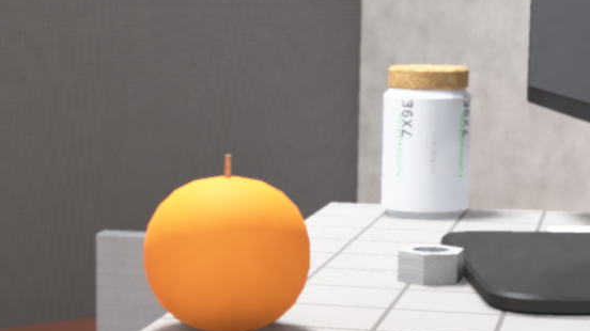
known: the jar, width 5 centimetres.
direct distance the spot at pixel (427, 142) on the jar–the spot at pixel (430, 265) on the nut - 22 centimetres
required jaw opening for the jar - 5 centimetres
